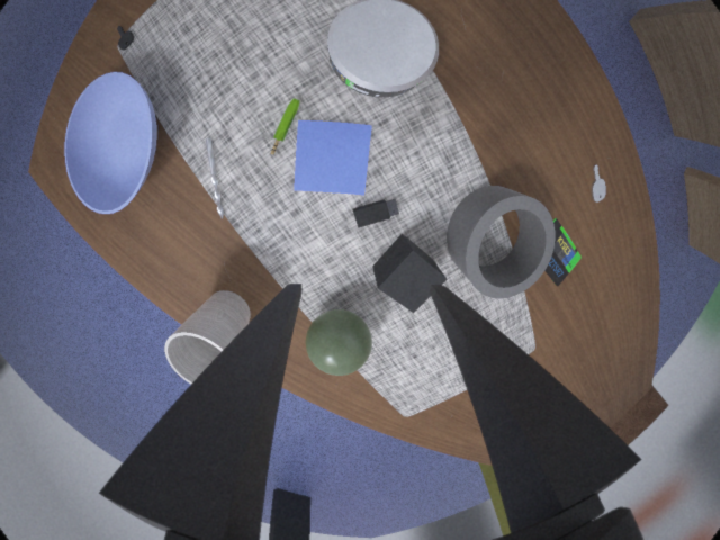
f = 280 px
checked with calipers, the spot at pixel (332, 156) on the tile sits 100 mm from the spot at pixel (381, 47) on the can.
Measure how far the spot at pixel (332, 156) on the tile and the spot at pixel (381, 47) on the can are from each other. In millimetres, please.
100
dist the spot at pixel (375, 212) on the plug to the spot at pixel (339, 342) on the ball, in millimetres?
118
